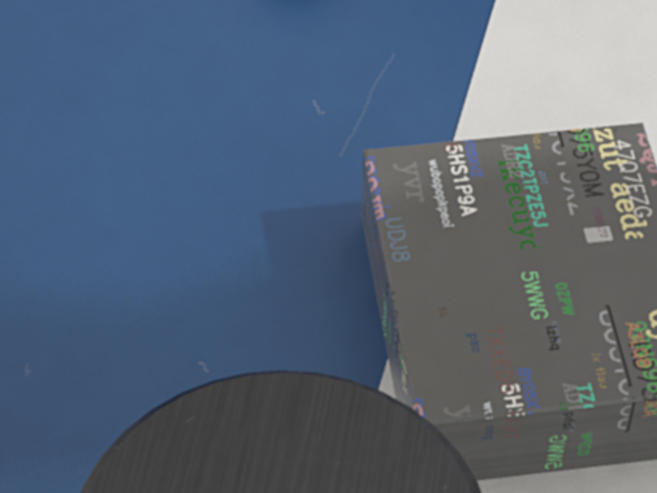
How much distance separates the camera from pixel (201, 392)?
31.2 cm

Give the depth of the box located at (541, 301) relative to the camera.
45 cm

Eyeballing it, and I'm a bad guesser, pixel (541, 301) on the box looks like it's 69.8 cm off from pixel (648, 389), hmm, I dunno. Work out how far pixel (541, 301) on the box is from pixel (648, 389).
3.4 cm

